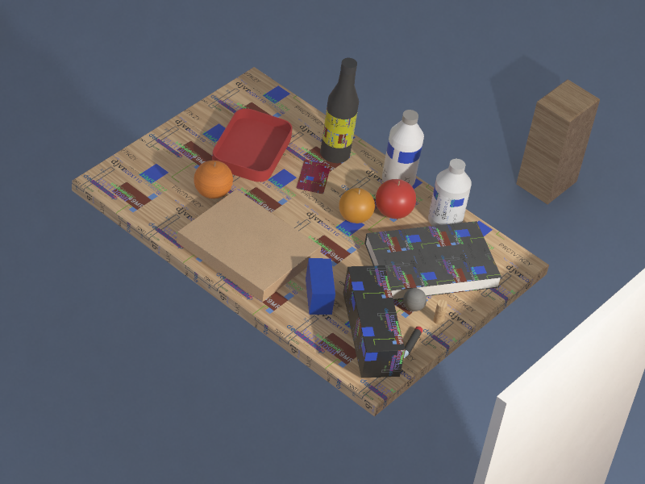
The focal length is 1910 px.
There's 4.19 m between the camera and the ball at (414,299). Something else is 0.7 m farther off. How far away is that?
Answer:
It works out to 4.89 m.
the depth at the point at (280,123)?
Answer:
The depth is 4.59 m.
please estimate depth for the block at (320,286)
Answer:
It's 4.16 m away.
